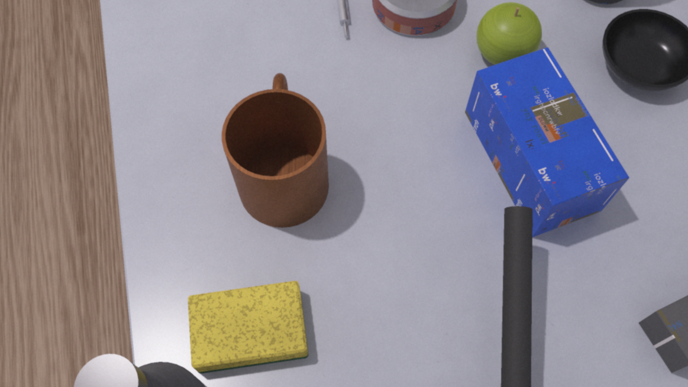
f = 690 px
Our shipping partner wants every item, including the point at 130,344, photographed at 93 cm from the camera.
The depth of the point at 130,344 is 138.4 cm.
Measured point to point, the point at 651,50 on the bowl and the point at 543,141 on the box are 20.5 cm apart.
